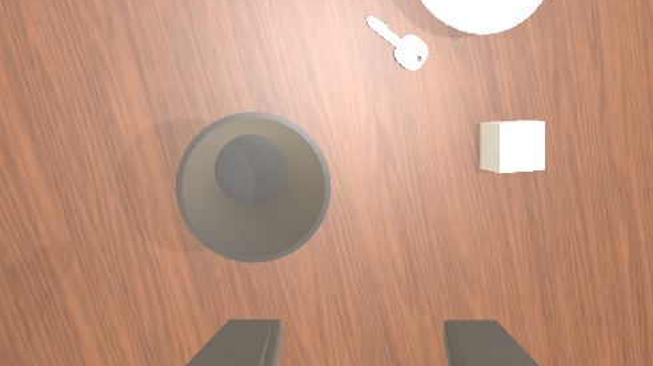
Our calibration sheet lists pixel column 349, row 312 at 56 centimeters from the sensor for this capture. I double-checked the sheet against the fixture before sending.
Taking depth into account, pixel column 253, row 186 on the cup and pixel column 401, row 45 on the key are 19 centimeters apart.
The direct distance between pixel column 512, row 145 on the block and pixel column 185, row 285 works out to 34 centimeters.
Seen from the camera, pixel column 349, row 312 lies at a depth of 56 centimeters.
